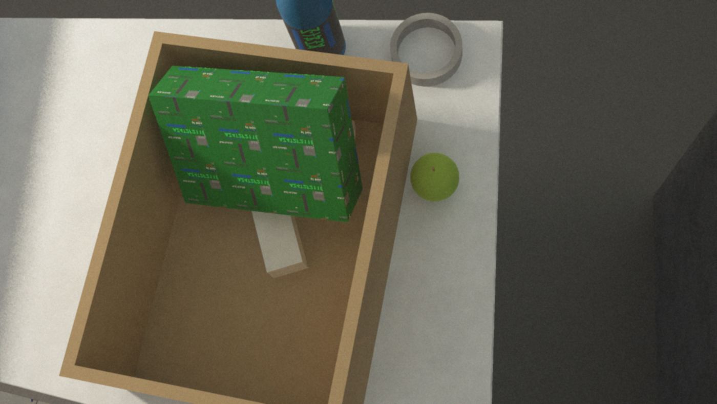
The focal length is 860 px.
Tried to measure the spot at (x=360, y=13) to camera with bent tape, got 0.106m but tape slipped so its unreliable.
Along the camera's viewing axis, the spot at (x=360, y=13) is 2.088m out.
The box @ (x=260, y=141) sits 0.947m from the camera.
